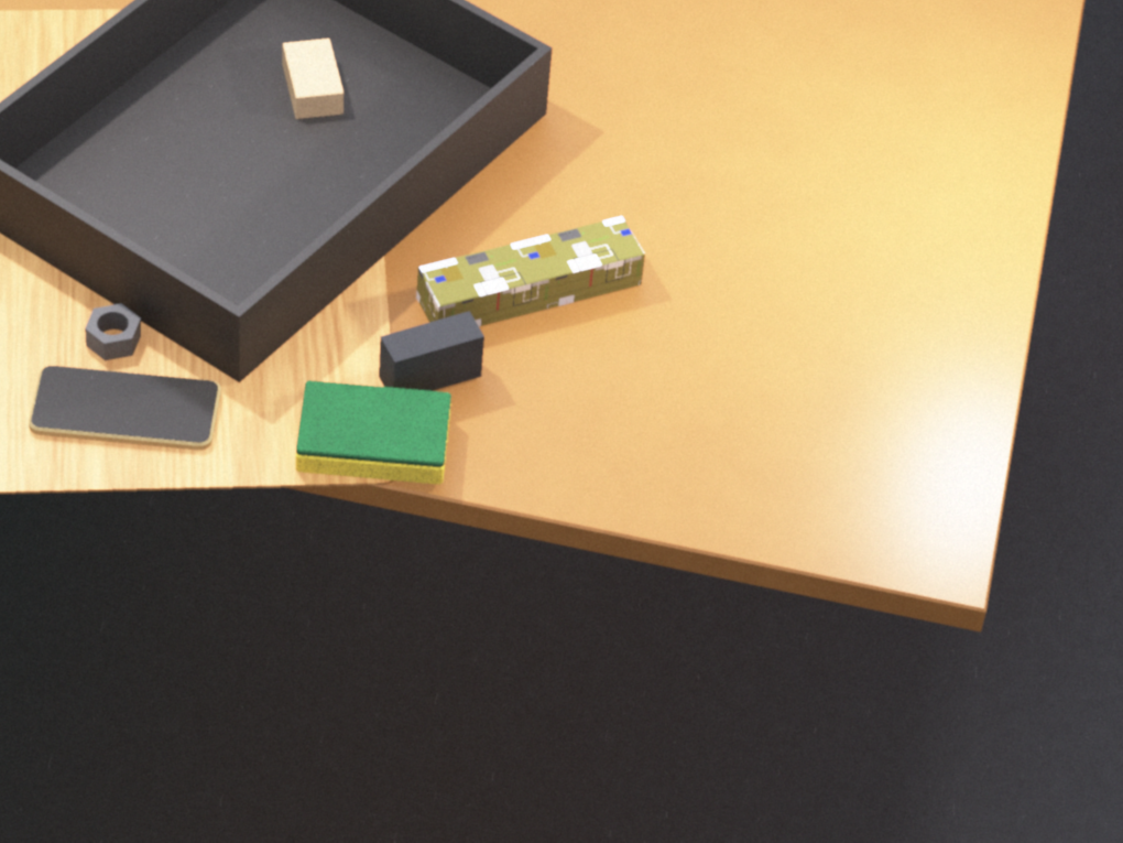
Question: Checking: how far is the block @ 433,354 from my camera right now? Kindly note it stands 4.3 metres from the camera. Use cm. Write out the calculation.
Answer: Distance from the camera ~ 430.0 cm (as stated)
So the depth is 430.0 cm.
